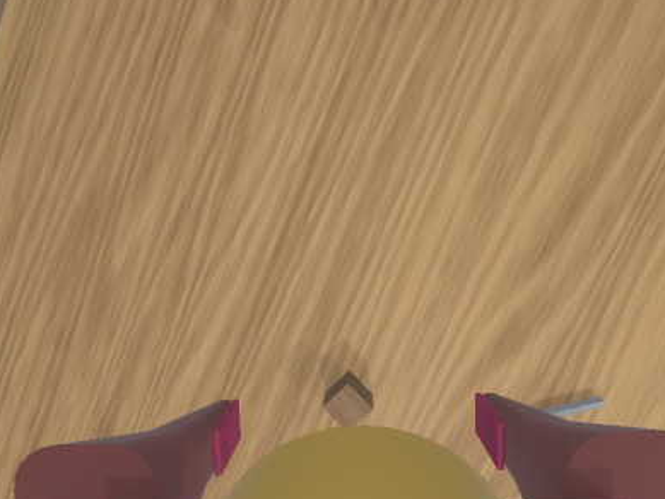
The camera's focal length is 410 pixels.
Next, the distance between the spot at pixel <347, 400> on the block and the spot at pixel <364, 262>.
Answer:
around 10.5 cm
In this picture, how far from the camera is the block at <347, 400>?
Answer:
around 30.2 cm
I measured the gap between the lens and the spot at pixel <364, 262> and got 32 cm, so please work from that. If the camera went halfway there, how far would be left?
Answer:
16 cm
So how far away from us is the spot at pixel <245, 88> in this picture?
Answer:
around 31.8 cm
